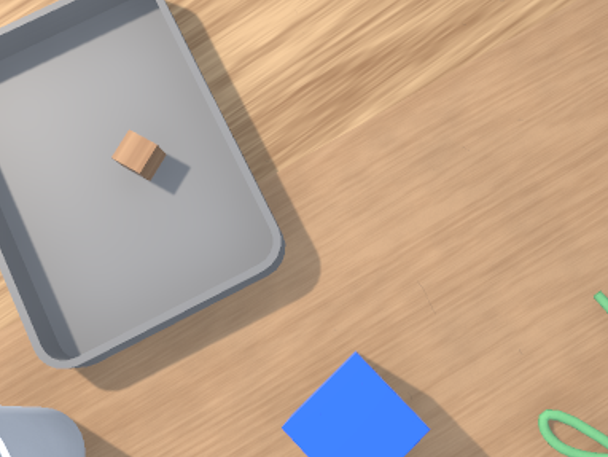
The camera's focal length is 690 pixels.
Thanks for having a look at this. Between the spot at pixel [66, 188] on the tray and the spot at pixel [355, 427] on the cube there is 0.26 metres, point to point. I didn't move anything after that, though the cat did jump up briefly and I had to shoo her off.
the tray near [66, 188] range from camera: 0.5 metres
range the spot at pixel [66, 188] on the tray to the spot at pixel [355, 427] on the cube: 0.26 metres
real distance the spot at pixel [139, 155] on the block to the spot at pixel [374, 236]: 0.17 metres
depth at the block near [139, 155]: 0.47 metres
